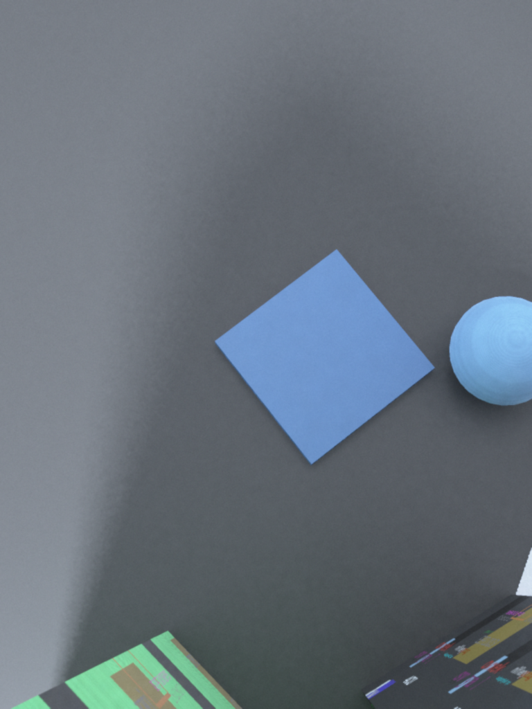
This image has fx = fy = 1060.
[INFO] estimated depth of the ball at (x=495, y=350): 0.334 meters
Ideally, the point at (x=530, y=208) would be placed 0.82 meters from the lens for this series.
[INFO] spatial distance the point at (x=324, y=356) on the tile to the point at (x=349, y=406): 0.019 meters
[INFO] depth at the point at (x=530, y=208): 0.38 meters
